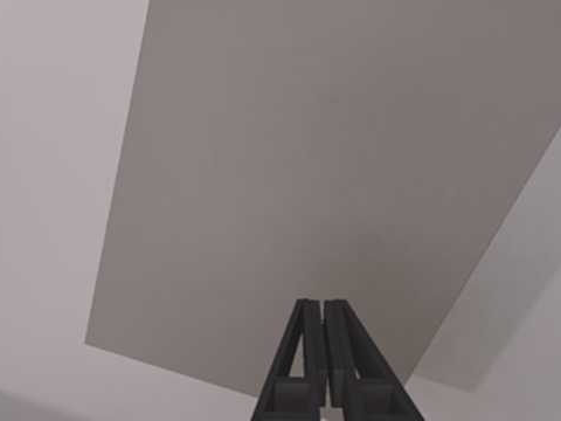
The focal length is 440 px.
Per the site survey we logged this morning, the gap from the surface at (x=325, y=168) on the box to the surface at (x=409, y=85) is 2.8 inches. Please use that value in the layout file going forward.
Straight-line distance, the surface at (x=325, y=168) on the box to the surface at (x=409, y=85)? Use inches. 2.8 inches.
